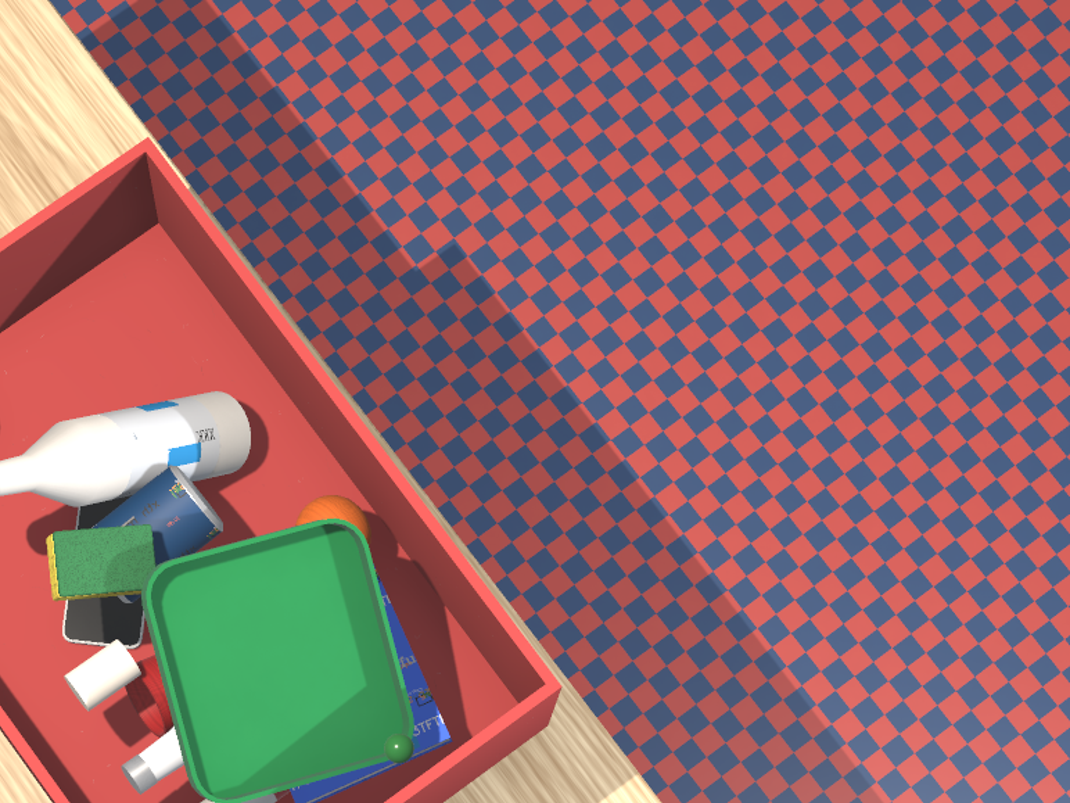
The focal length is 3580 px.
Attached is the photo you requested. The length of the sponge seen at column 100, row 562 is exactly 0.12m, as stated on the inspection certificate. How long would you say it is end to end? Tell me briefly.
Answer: It's 0.12m long.
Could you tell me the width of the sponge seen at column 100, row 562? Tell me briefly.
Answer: 0.07m
